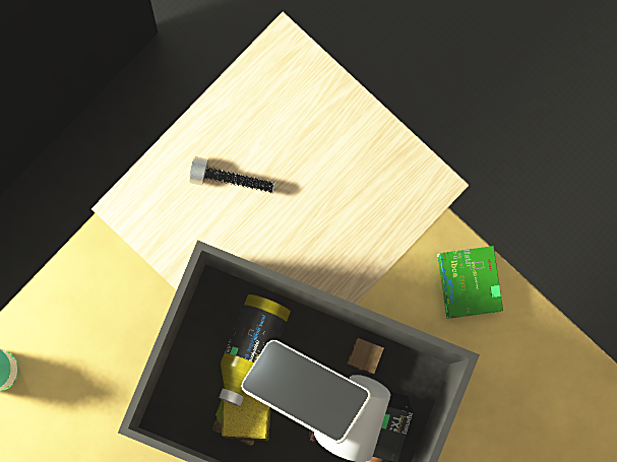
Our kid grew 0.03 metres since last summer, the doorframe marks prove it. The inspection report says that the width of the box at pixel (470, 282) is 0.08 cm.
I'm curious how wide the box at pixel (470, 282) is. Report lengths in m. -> 0.08 cm can't be right. It looks like about 0.08 metres.
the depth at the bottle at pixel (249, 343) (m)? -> 2.32 metres
